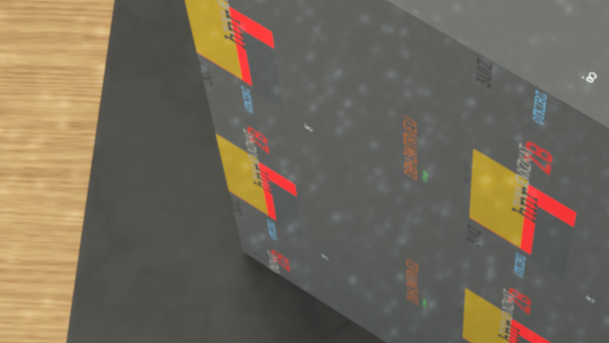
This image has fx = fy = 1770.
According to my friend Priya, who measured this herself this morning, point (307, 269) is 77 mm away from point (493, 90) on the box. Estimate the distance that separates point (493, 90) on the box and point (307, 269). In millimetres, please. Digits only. 77
